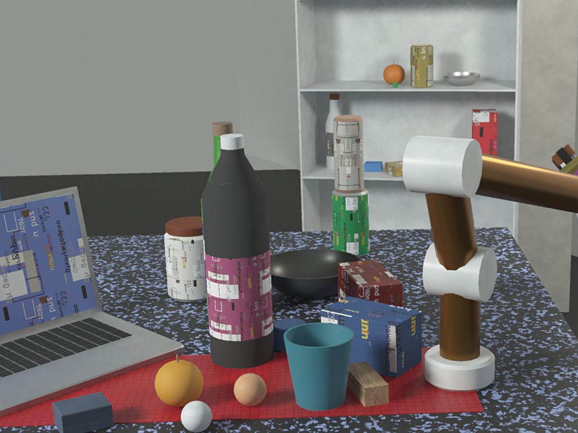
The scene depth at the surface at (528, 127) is 326 centimeters.
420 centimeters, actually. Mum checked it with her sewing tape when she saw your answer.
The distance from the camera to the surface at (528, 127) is 420 centimeters.
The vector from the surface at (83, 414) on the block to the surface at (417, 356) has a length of 58 centimeters.
